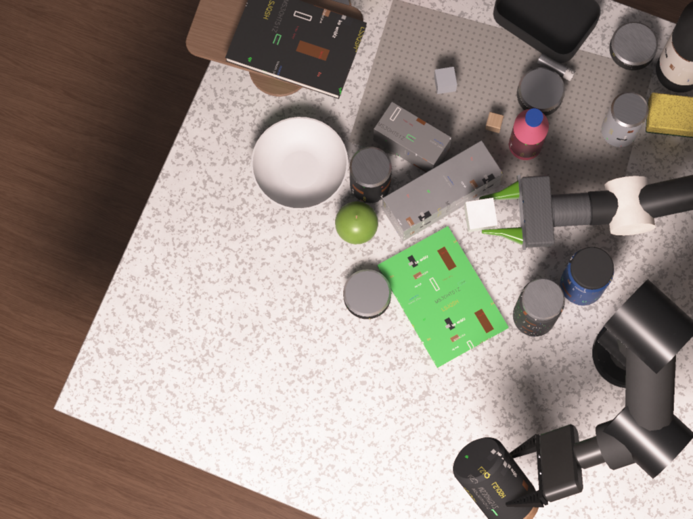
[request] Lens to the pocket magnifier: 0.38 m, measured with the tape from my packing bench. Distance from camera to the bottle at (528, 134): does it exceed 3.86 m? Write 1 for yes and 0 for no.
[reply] 0
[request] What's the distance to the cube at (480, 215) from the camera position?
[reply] Around 2.68 m
